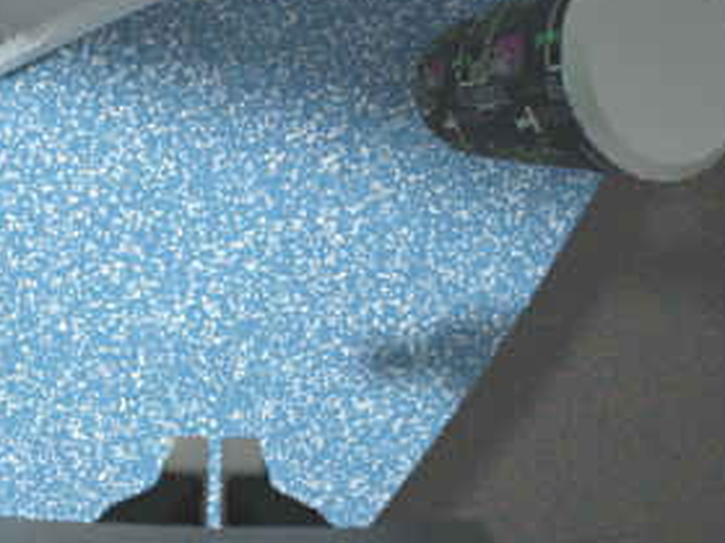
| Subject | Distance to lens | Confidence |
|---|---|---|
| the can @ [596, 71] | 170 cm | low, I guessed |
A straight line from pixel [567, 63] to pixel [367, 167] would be 14 cm long.
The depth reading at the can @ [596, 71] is 14 cm.
